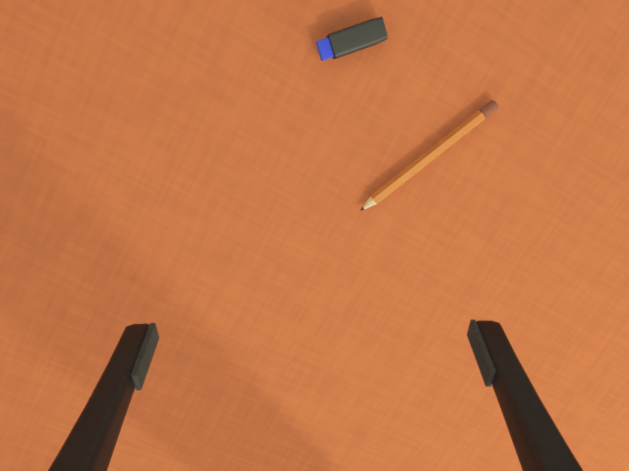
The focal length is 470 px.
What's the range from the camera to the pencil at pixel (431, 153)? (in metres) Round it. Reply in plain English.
Approximately 0.31 m.
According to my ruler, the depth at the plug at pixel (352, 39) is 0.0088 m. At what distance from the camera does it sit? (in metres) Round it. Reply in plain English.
It looks closer to 0.28 m, so I'd double-check that 0.0088 m.
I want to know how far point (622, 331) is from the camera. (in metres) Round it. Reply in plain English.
I'd say 0.37 m.
